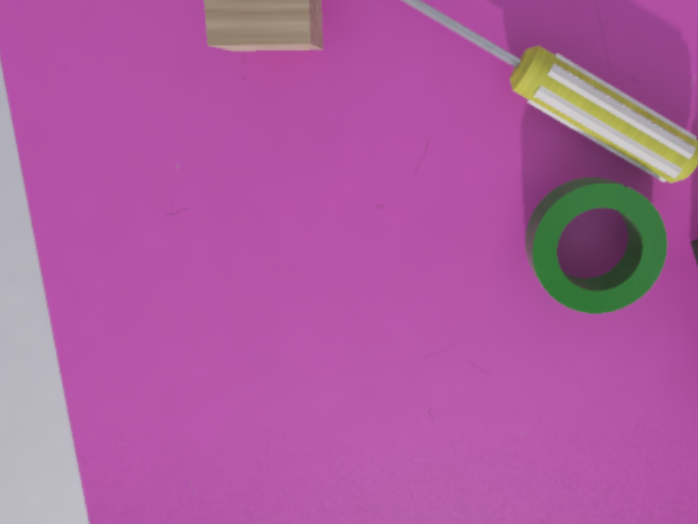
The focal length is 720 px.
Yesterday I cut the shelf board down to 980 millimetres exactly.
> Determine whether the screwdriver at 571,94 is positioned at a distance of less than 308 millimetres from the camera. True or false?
true
